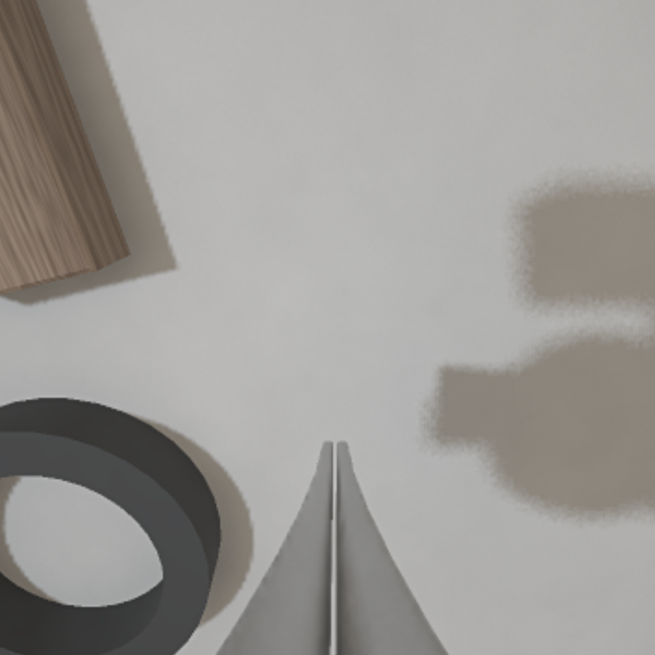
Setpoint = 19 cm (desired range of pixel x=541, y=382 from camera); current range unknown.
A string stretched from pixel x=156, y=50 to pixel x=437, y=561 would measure 19.5 cm.
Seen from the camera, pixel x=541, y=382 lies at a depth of 17.9 cm.
